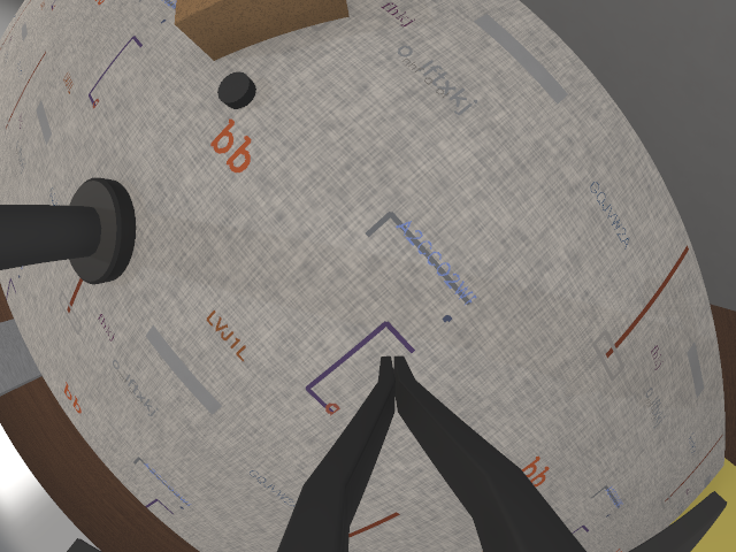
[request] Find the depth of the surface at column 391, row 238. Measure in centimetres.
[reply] 19
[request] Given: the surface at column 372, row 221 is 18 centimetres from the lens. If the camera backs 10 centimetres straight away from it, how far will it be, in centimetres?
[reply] 28
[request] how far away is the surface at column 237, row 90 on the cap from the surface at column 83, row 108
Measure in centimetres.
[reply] 19.7
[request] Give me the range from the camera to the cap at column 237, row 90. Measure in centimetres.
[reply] 16.2
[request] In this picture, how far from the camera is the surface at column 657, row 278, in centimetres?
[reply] 17.2
